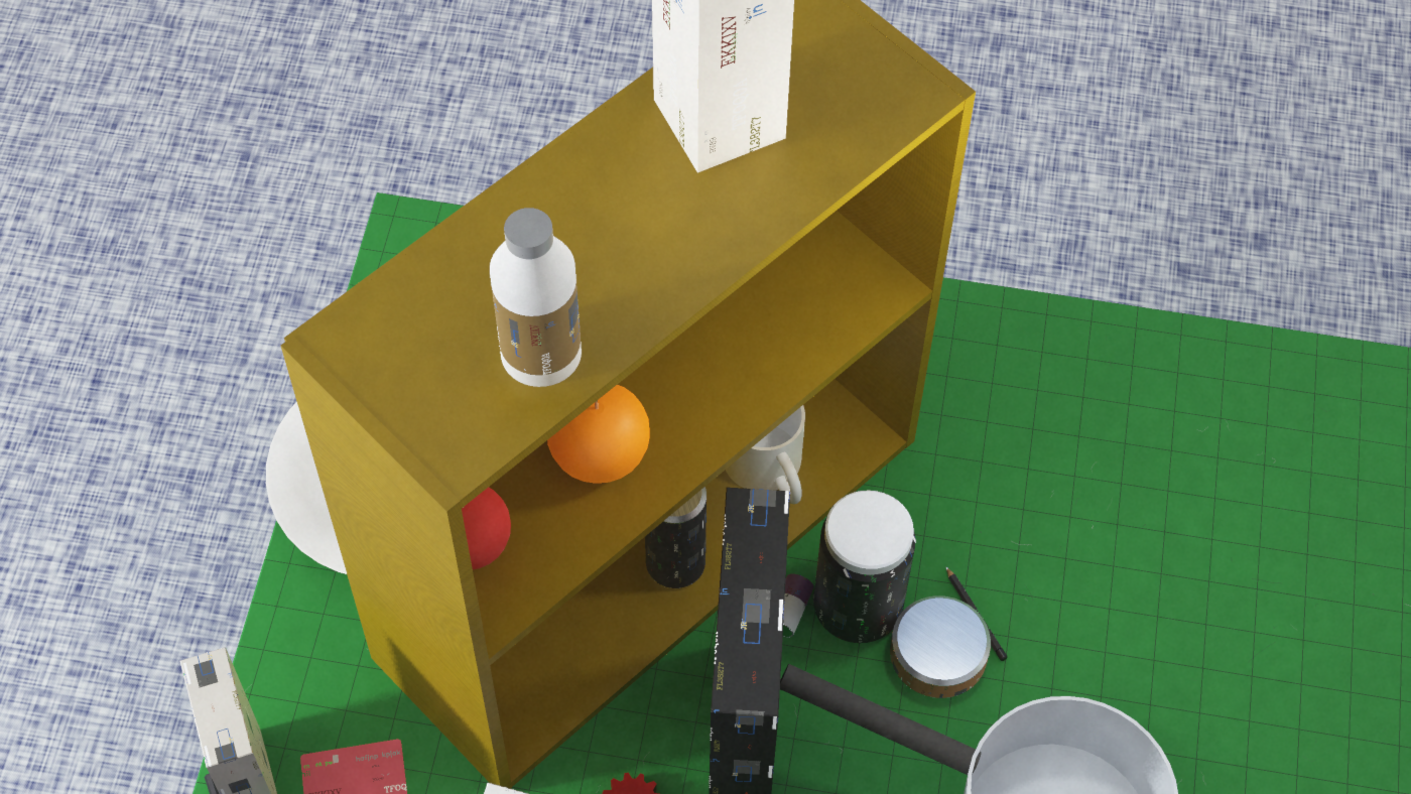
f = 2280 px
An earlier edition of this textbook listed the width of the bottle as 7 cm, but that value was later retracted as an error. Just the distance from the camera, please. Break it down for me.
Physical size ≈ 5.3 cm
Endpoints: (494, 300), (576, 293)
Size in pixels = sqrt((576 - 494)^2 + (300 - 293)^2) = 82 px
Depth = focal length * physical size / size in pixels = 2280 * 5.3 / 82 = 147.4 cm
